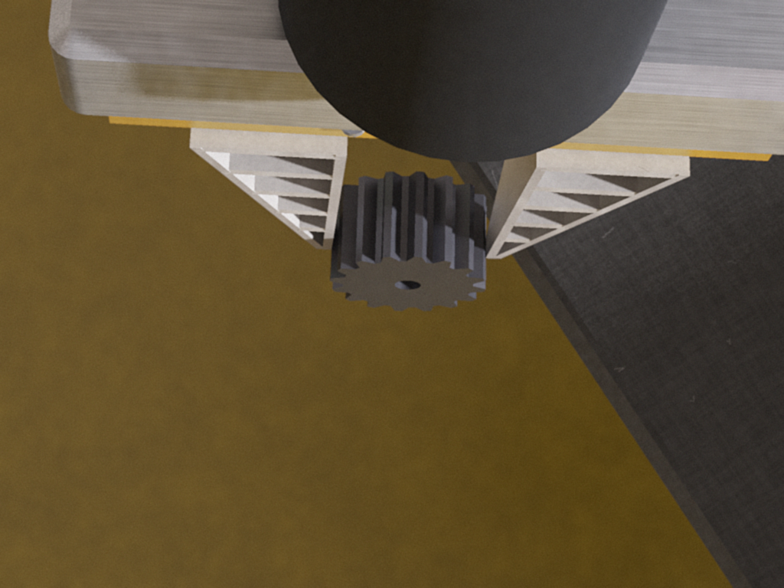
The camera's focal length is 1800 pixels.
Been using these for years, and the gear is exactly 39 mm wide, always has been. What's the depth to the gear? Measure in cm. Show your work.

Actual size ≈ 3.9 cm (from the question)
Opposite edges: (333, 241), (485, 241)
Size in the image = 485 - 333 = 152 px
Distance from the camera = focal length × actual size / size in the image = 1800 × 3.9 / 152 = 46.2 cm
